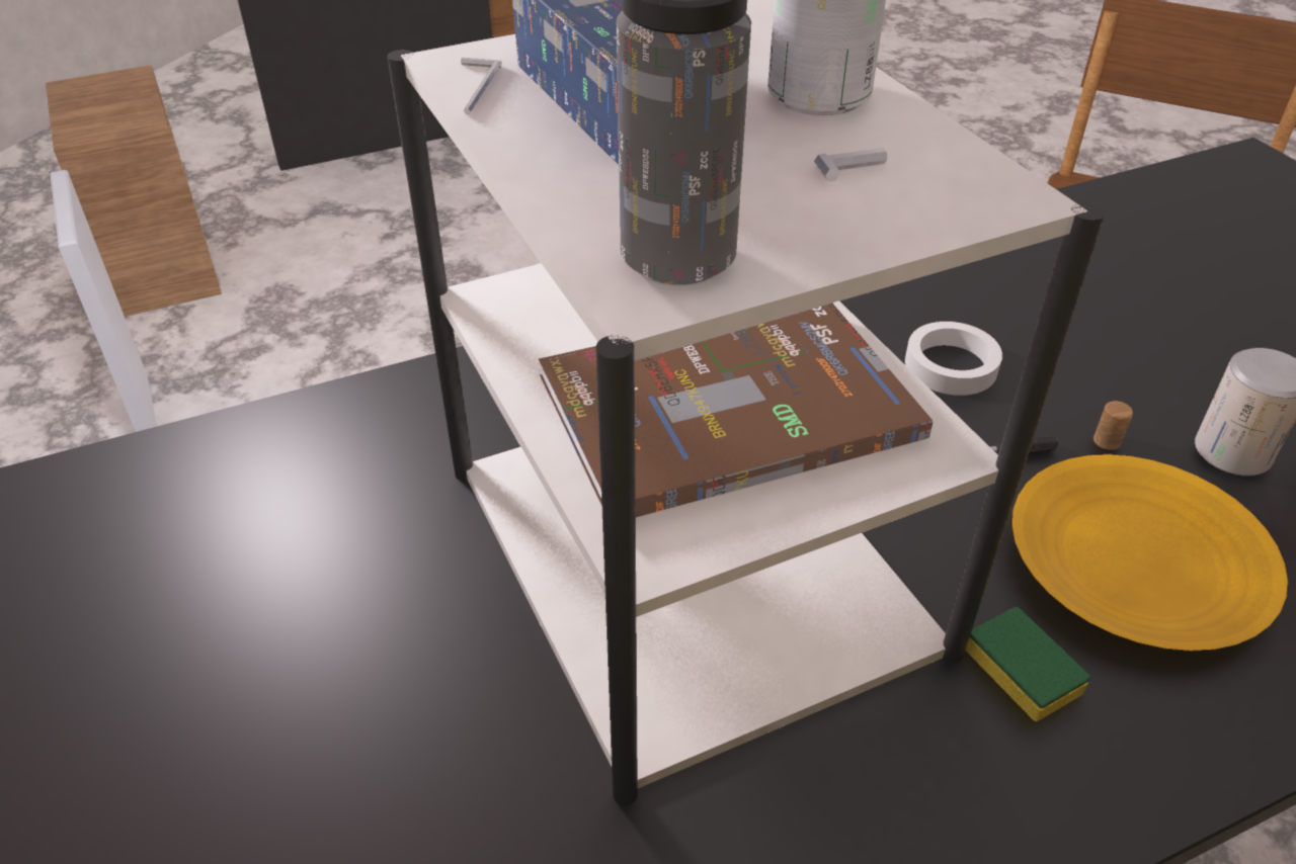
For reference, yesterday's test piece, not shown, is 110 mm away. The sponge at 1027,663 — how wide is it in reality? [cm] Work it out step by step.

Distance from the camera ≈ 91.3 cm
Opposite edges: (1001, 687), (1051, 638)
Apparent size = √((1051 − 1001)² + (687 − 638)²) = 70 px
Focal length ≈ 1110 px
Real size = distance from the camera × apparent size / focal length = 91.3 × 70 / 1110 = 5.8 cm
